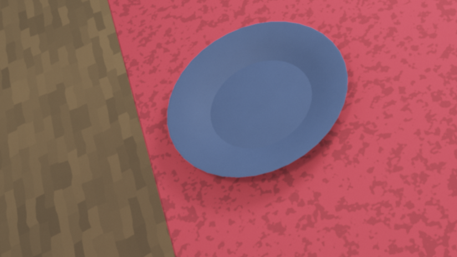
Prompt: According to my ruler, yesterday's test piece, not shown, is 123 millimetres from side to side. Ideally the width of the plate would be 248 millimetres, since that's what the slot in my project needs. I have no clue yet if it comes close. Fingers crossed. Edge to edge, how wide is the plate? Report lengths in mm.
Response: 202 millimetres

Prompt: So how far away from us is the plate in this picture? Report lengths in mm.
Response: 856 millimetres

